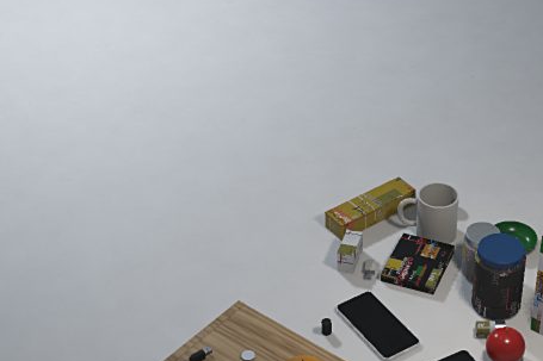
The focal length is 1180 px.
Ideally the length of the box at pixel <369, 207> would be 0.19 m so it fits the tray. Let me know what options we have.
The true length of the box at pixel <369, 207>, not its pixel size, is 0.18 m.
